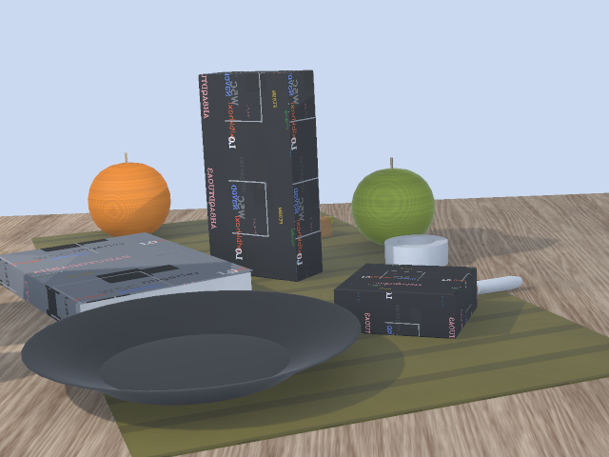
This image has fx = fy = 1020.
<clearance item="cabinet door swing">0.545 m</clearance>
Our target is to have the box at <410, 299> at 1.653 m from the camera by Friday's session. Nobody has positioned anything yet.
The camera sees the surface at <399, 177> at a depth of 0.902 m.
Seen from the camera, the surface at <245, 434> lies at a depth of 0.511 m.
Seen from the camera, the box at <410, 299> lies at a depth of 0.653 m.
